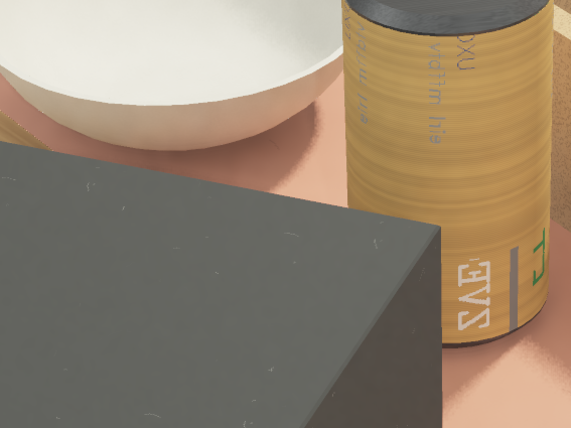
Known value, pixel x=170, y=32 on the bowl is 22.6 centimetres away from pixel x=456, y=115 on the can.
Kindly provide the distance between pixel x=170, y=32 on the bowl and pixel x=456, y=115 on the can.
22.6 centimetres
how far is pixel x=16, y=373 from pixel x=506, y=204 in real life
about 17.8 centimetres
